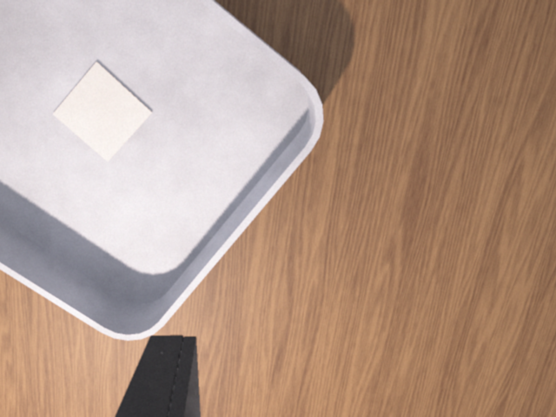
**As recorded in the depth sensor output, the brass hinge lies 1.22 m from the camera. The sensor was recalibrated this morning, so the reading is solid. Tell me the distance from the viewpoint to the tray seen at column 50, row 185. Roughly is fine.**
About 0.37 m from the camera.

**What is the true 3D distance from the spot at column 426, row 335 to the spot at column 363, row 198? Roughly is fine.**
Close to 0.14 m.

